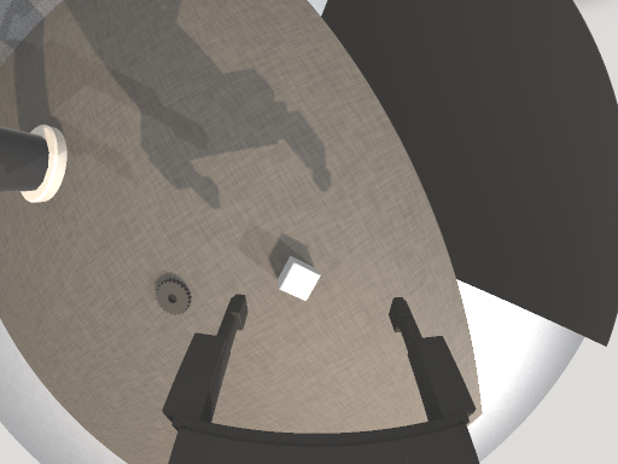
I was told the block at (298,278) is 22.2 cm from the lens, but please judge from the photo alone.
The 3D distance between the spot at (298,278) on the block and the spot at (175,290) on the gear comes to 12.1 cm.
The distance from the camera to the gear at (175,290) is 21.2 cm.
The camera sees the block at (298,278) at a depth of 21.3 cm.
